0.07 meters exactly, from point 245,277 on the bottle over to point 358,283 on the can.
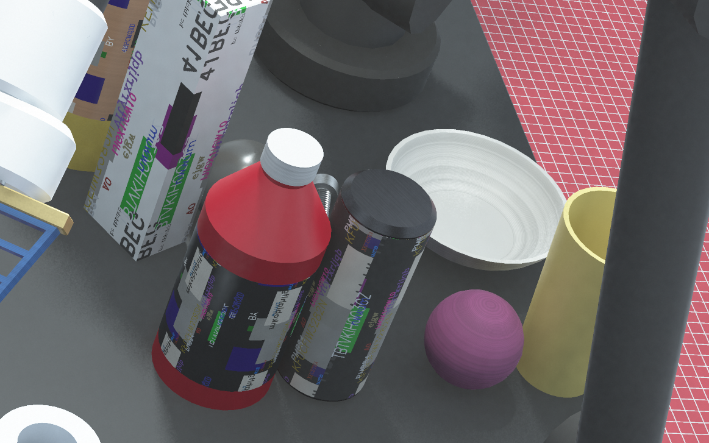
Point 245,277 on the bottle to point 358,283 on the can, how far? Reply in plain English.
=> 0.07 meters
